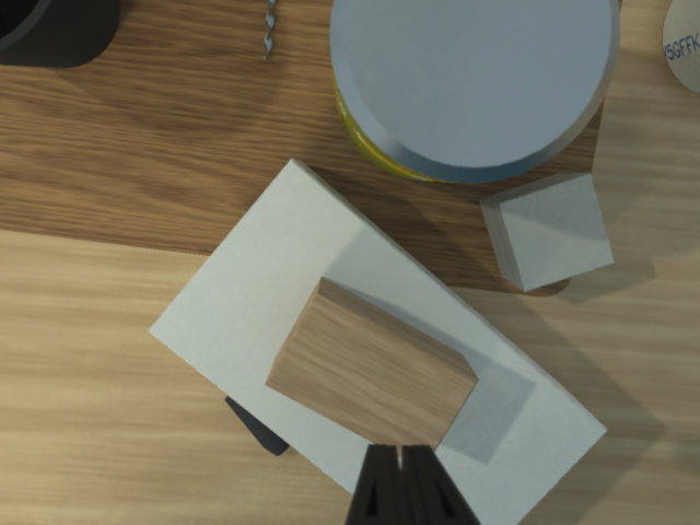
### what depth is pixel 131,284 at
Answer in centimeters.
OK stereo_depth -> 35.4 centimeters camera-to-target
35.4 centimeters

